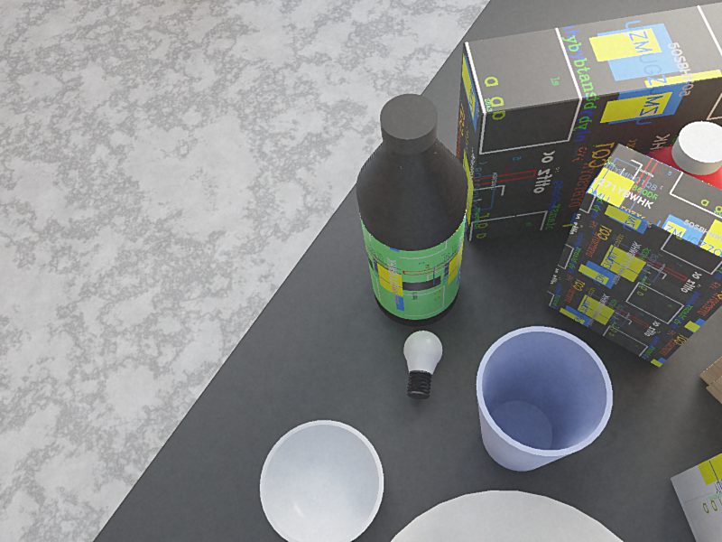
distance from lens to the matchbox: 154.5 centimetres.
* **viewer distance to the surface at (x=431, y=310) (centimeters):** 48.6
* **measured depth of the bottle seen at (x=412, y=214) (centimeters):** 37.2
